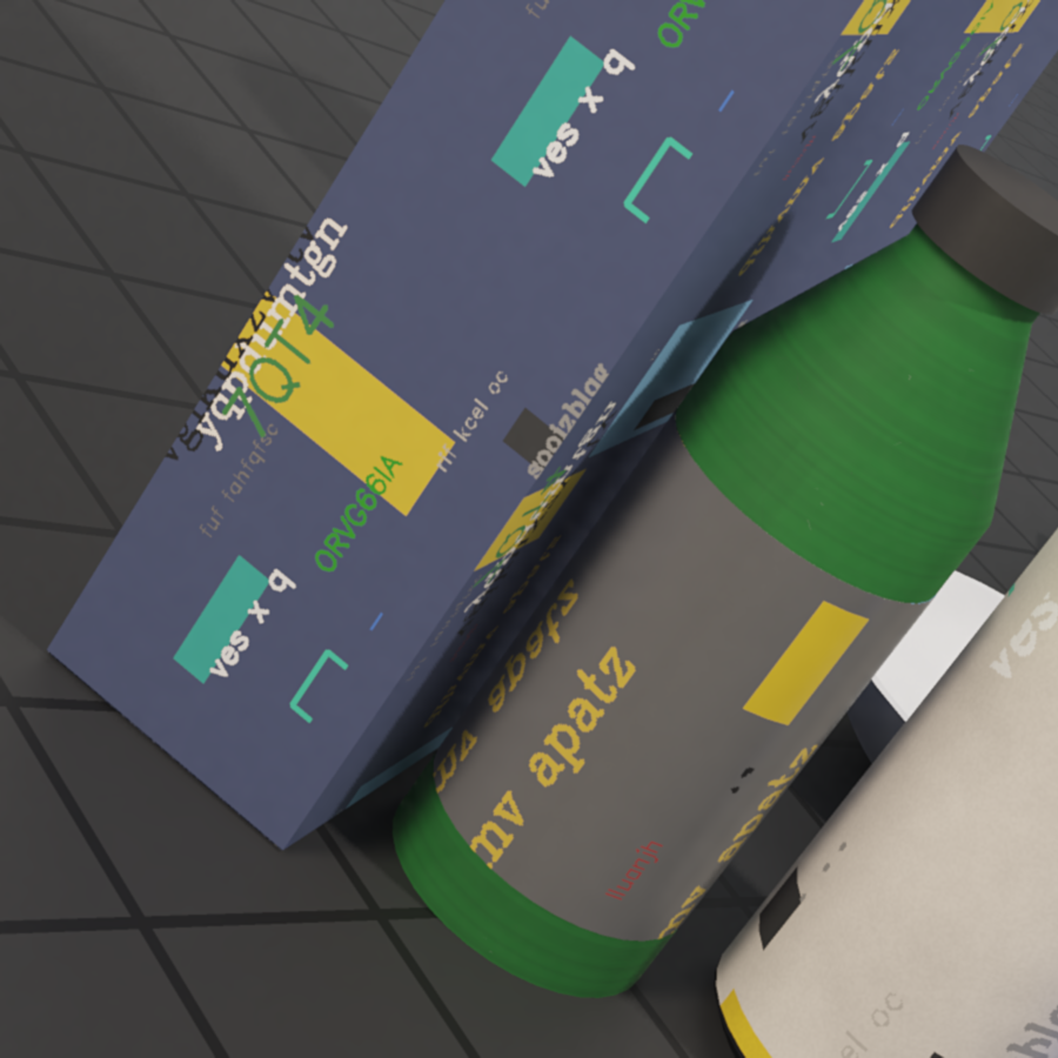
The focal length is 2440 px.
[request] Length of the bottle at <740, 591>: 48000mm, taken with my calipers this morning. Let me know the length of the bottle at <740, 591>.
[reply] About 167mm, going by the photo. Is 48000mm a typo?
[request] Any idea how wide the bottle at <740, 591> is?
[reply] 55mm wide.
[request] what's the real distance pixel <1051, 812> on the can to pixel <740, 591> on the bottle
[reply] ~67mm
